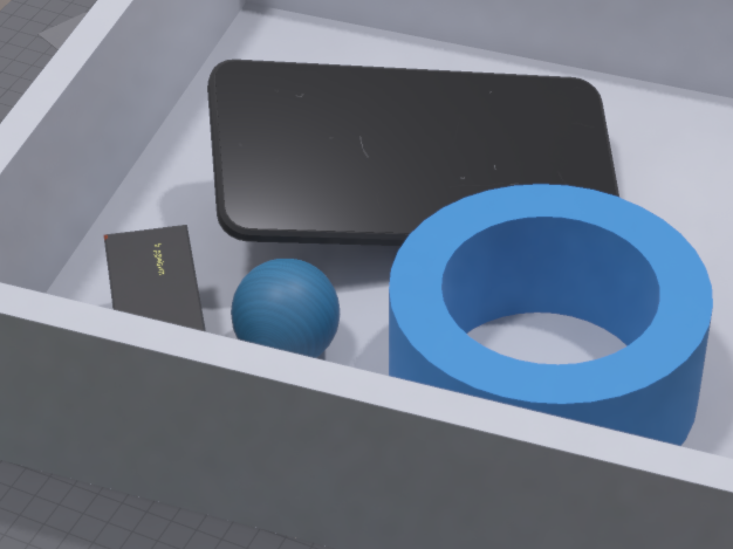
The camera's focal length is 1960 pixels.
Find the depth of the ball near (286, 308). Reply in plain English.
The ball near (286, 308) sits about 693mm away.

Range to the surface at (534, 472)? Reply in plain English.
Estimated at 602mm.

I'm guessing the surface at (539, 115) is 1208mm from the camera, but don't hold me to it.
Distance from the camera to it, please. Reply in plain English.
780mm, roughly.

